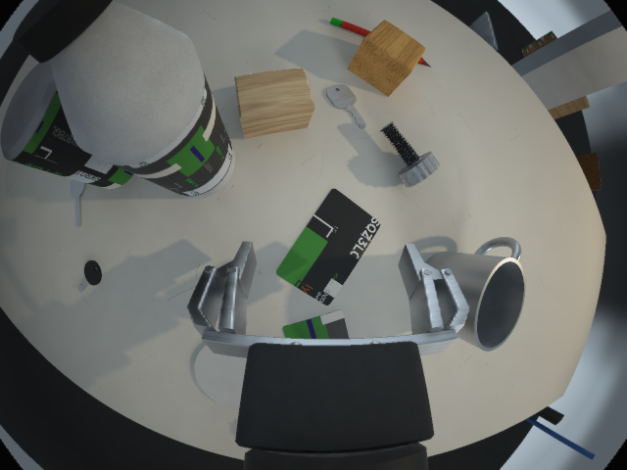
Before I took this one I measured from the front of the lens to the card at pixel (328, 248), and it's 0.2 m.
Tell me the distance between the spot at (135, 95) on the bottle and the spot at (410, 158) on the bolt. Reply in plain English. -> 0.203 m
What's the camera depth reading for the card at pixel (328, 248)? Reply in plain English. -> Depth: 0.2 m.
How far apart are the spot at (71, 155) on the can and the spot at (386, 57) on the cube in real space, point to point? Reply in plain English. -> I get 0.259 m.
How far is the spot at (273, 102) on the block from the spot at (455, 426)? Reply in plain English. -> Straight line: 0.508 m.
